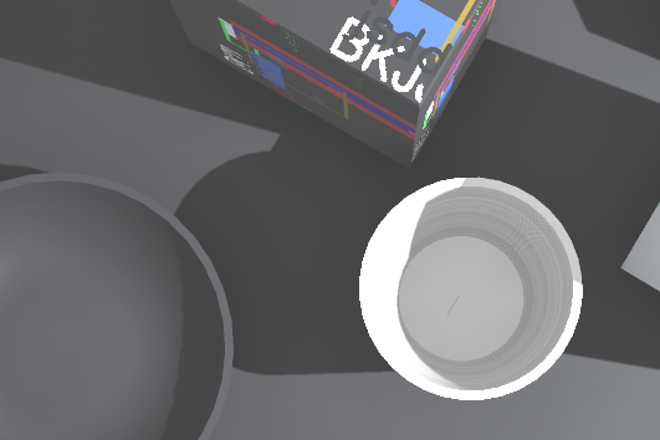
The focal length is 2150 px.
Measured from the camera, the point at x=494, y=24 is 79.6 centimeters away.
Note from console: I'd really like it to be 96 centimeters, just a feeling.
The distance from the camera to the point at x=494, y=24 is 79.6 centimeters.
